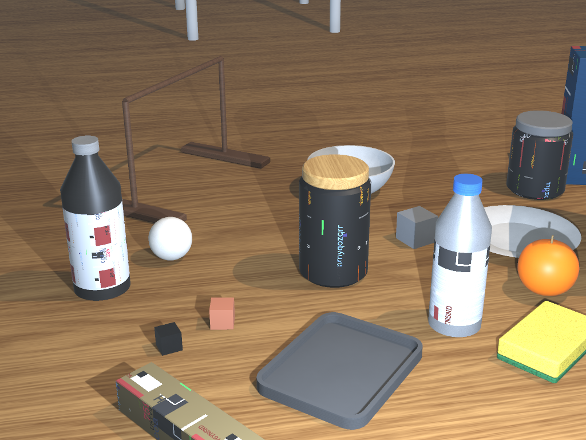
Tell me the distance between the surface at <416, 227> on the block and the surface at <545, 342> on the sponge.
11 inches
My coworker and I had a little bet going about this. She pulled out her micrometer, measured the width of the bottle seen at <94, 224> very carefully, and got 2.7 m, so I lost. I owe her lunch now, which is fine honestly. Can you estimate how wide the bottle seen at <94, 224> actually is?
Roughly 2.7 inches. The 2.7 m figure must have the wrong number or unit.
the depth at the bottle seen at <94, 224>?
38.4 inches
